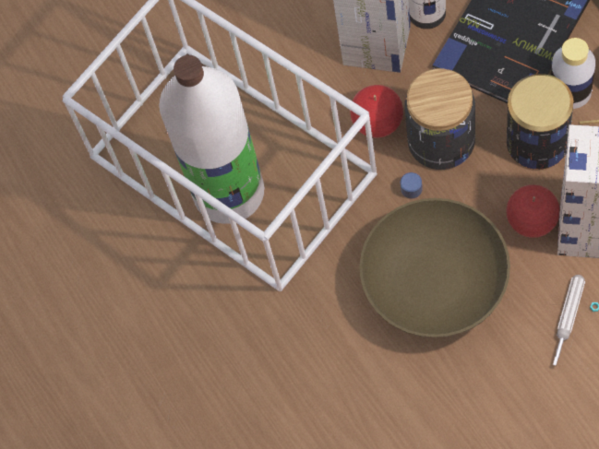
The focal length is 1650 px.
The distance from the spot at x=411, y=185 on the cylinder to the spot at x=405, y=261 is 0.09 metres.
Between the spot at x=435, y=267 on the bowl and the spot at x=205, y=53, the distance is 0.41 metres.
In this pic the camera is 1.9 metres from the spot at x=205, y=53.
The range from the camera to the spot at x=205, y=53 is 1.9 metres.
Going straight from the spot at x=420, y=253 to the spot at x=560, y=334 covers 0.17 metres.
